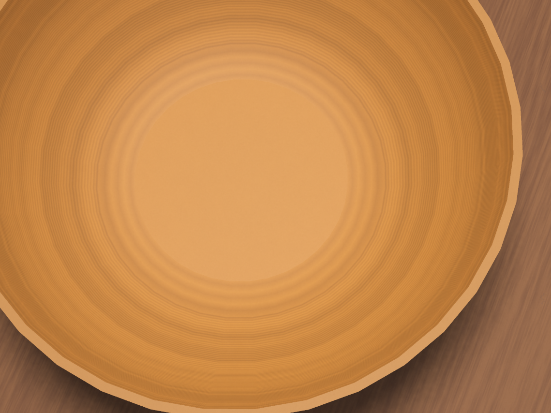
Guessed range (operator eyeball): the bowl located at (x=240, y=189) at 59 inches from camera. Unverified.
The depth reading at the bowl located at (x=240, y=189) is 19 inches.
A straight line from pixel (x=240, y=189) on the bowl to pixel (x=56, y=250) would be 3 inches long.
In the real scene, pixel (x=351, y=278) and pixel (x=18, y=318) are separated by 5 inches, point to point.
